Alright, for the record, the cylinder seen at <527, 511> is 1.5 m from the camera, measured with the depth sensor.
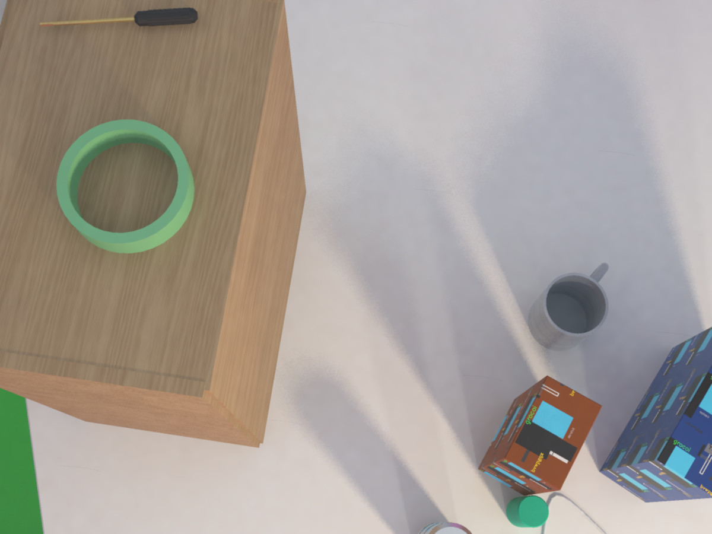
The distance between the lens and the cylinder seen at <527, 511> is 1.5 m.
